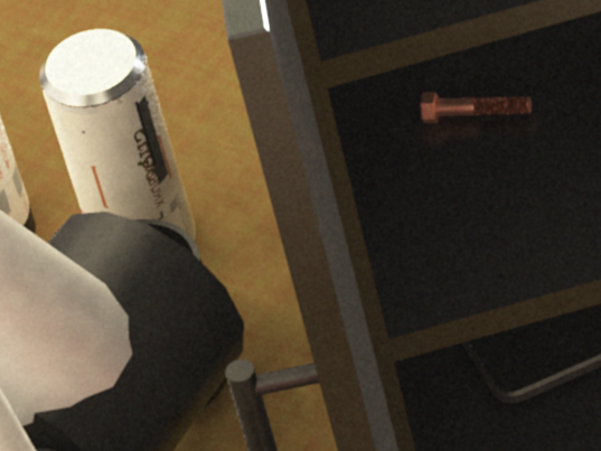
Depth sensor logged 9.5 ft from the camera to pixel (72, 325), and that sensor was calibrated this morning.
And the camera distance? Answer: 9.5 ft.
